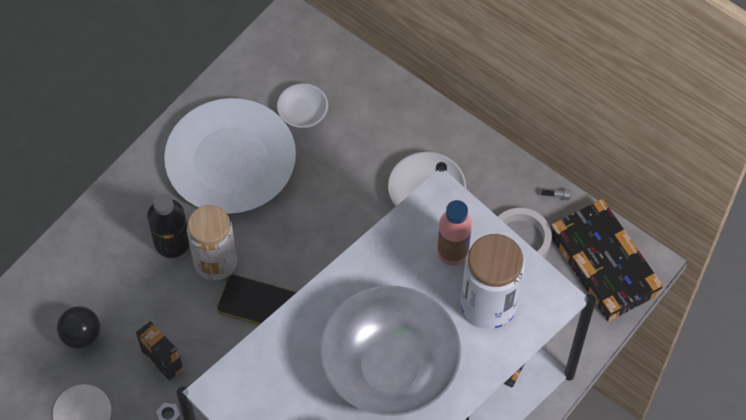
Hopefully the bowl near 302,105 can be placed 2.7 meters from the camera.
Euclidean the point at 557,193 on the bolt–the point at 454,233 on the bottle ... 0.5 meters
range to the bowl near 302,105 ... 2.9 meters
